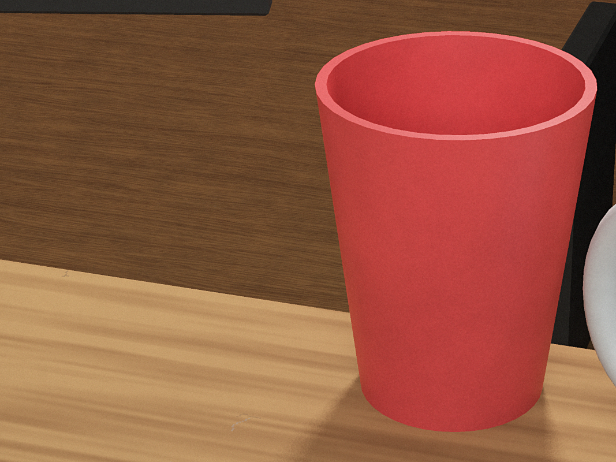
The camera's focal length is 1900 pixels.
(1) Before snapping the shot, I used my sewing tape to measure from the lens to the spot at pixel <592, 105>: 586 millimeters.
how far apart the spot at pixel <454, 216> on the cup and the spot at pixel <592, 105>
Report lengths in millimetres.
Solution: 57 millimeters.
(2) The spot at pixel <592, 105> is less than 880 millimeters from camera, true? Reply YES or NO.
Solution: YES.
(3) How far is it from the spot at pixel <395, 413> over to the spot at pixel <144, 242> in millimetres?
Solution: 2336 millimeters.
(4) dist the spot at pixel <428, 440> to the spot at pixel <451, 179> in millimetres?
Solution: 97 millimeters.
